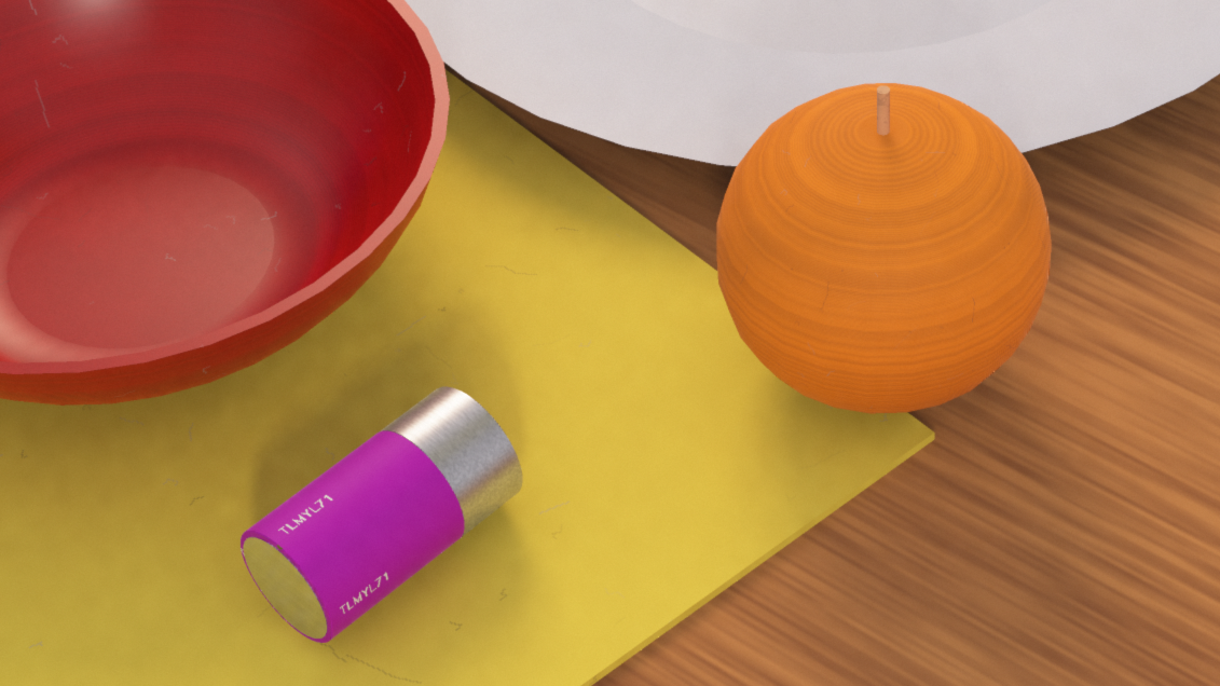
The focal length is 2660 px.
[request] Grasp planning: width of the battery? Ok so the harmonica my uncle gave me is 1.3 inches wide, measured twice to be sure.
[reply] 1 inch
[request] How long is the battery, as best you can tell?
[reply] 2.2 inches
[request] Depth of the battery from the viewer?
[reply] 19.6 inches
